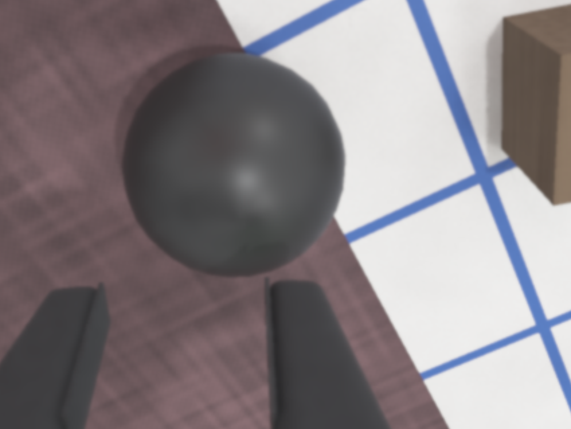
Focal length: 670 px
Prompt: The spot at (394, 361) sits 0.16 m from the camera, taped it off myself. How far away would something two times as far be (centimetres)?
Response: 32

